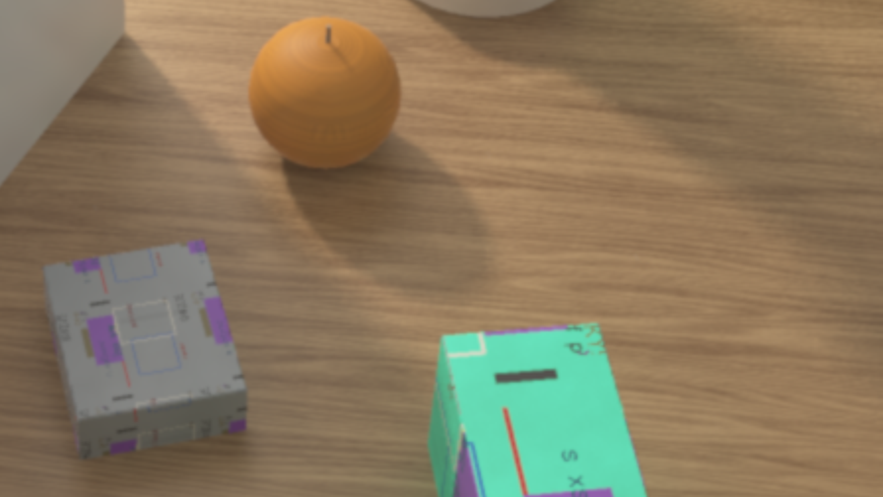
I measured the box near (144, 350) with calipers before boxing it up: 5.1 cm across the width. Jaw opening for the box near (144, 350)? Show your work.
Physical span = 5.1 cm (given)
So the width is 5.1 cm.
